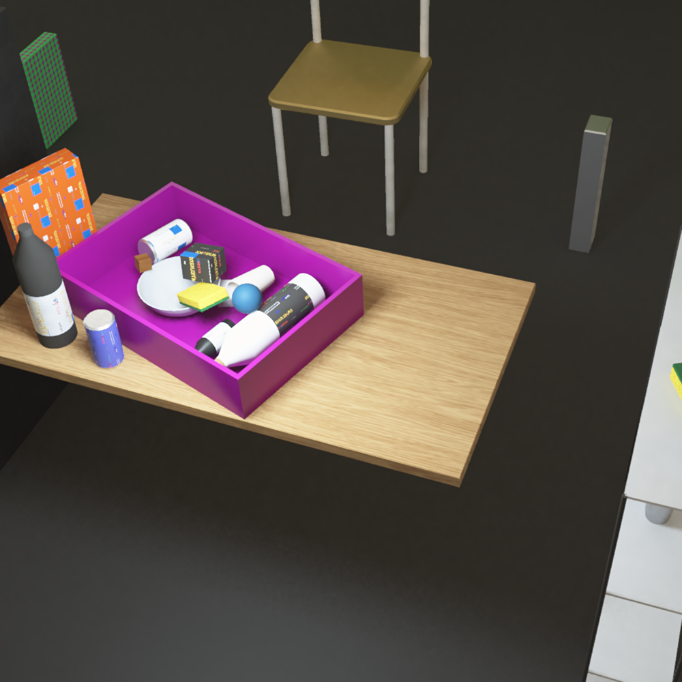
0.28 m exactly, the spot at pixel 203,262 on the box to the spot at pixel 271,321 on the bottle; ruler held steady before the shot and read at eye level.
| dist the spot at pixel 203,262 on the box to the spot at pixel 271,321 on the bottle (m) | 0.28 |
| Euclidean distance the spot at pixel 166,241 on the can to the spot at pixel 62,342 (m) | 0.44 |
